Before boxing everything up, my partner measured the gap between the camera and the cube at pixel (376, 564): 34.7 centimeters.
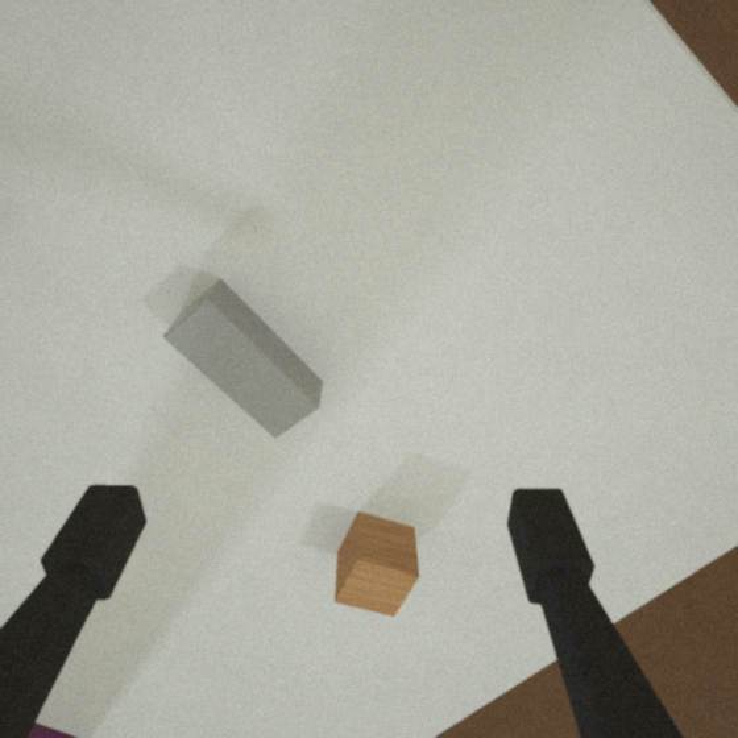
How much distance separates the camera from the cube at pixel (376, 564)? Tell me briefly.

Using the given value, 34.7 centimeters.

